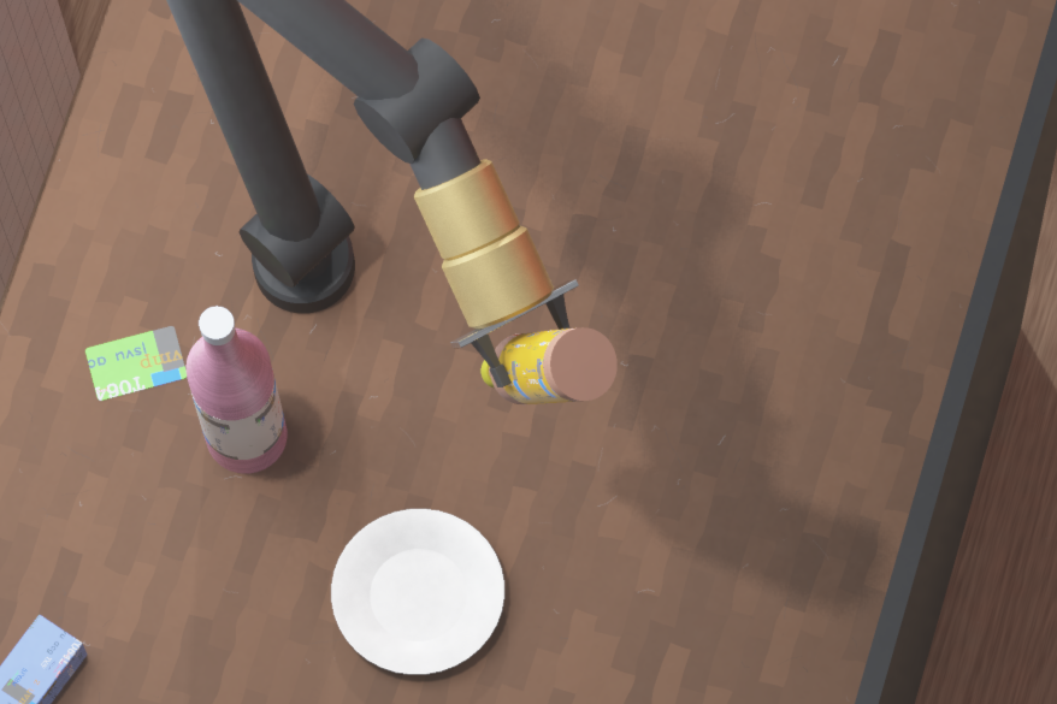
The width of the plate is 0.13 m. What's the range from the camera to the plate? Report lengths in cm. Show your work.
True size = 13.0 cm, as given
Edges: (331, 591), (503, 591)
Apparent size = 503 − 331 = 172 px
Focal length ≈ 4710 px
Depth = focal length × true size ÷ apparent size = 4710 × 13.0 ÷ 172 = 356.0 cm
